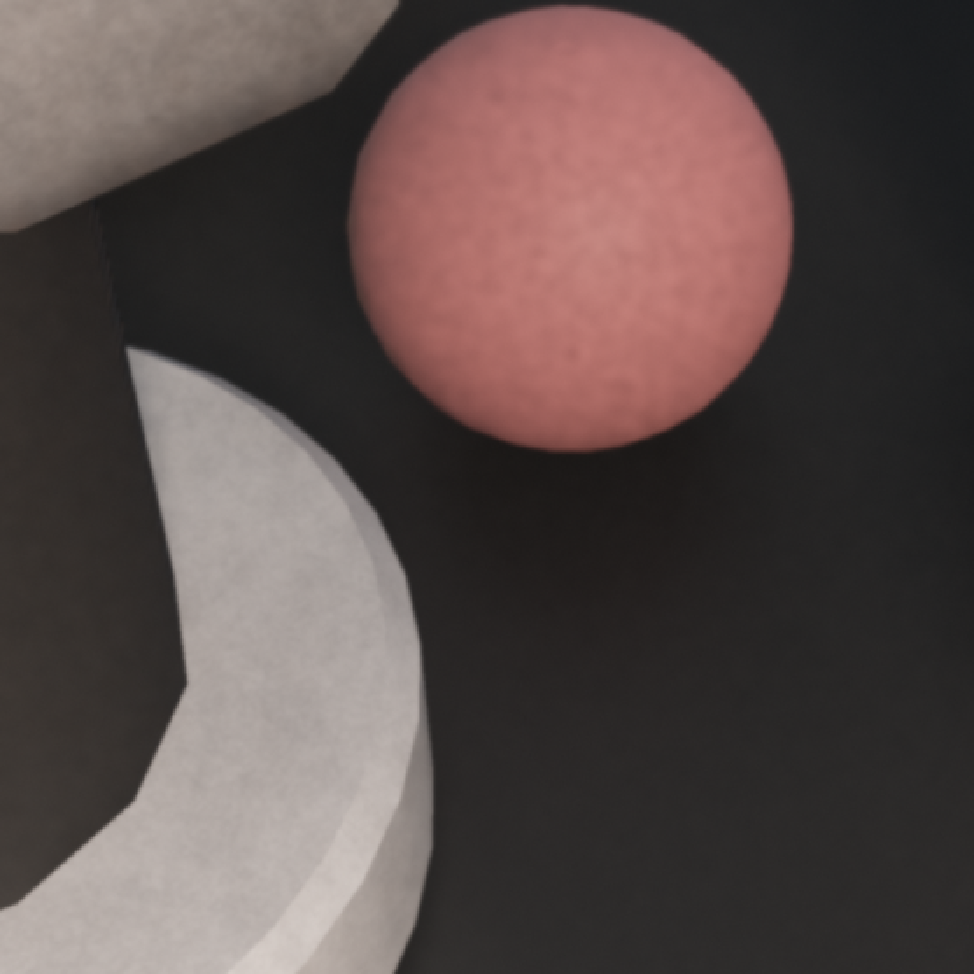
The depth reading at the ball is 31.7 cm.
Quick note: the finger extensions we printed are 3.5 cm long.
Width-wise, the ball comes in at 6.4 cm.
